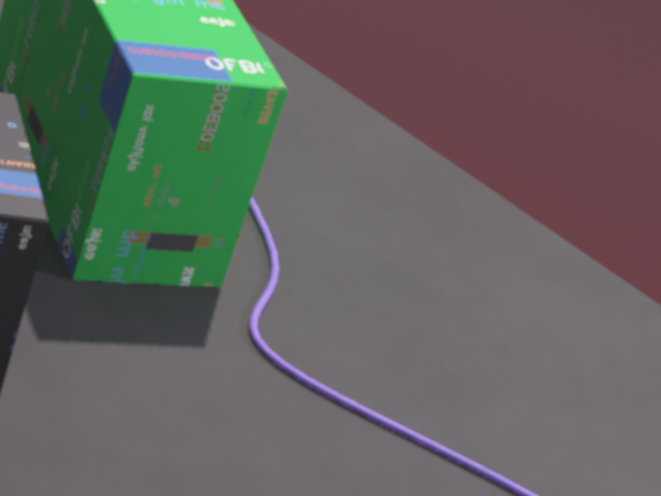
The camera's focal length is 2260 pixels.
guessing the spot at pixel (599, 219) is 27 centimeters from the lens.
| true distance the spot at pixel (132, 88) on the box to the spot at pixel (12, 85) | 14.2 centimeters |
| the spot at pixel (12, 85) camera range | 99.6 centimeters |
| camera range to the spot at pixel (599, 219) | 314 centimeters |
